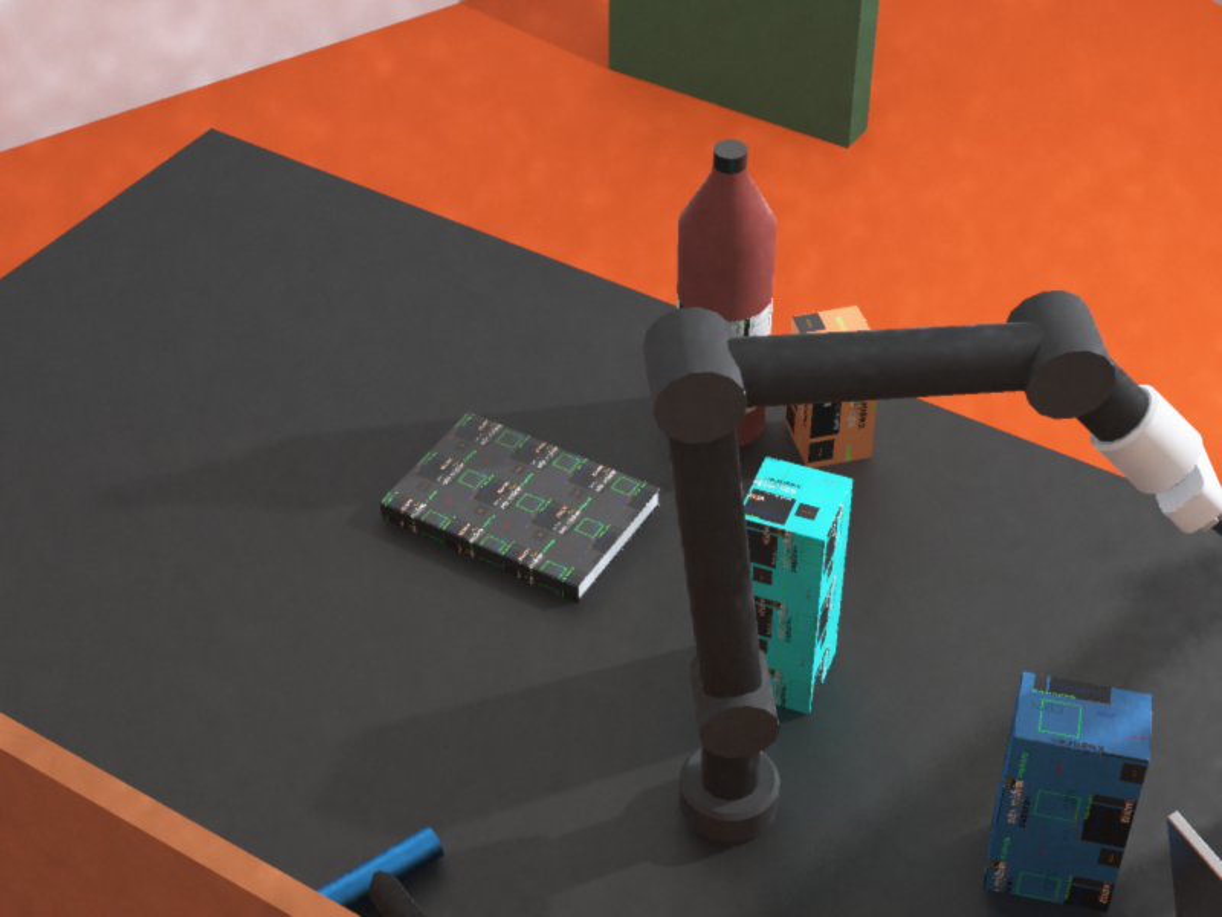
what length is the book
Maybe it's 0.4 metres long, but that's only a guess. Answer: 0.21 metres.
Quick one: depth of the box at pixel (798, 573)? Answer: 1.56 metres.
